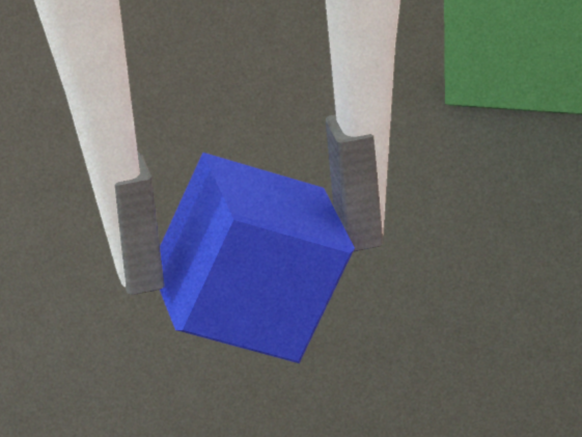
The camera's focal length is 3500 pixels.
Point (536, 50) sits 2407 millimeters from the camera.
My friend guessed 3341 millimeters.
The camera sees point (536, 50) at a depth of 2407 millimeters.
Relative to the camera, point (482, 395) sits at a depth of 2185 millimeters.
